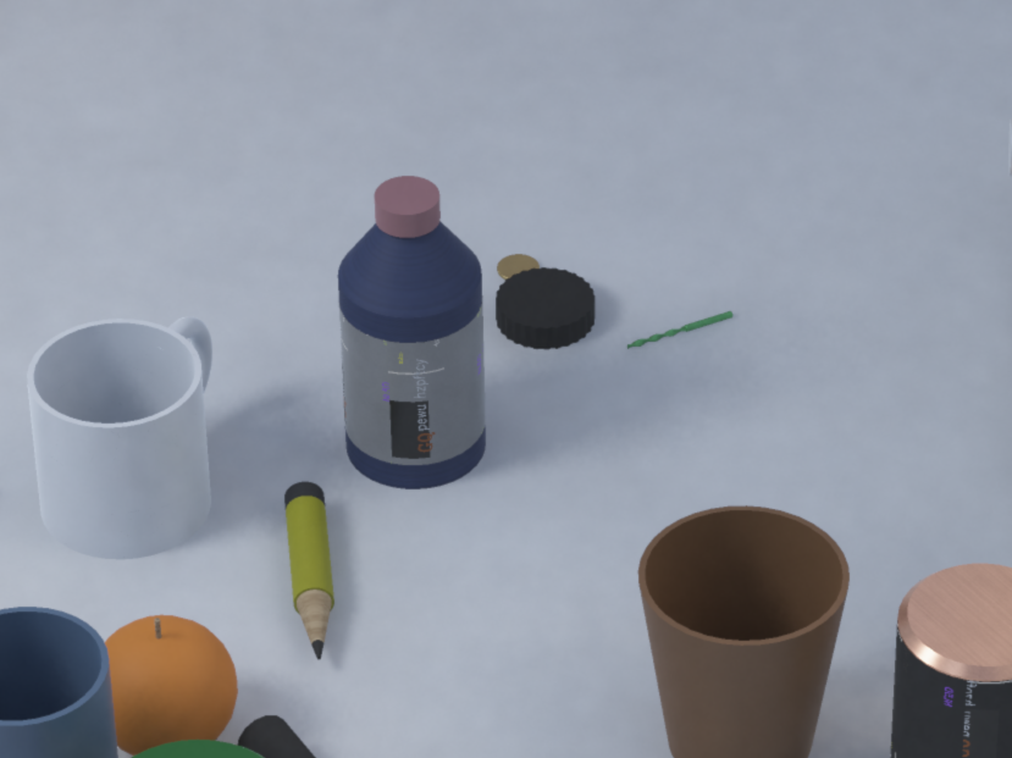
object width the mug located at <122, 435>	8 cm
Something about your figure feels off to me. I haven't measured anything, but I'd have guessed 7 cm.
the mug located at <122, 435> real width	8 cm
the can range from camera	203 cm
